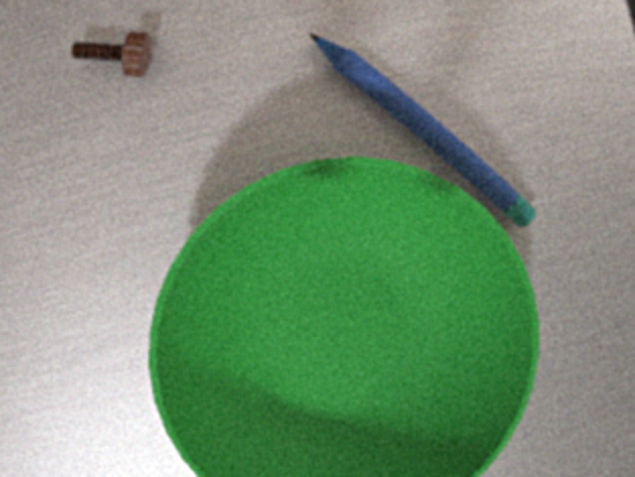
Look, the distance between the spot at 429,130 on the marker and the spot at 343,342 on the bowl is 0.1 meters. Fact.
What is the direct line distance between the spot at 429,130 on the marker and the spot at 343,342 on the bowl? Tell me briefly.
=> I get 0.1 meters.
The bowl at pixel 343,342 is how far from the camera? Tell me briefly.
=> That's 0.259 meters.
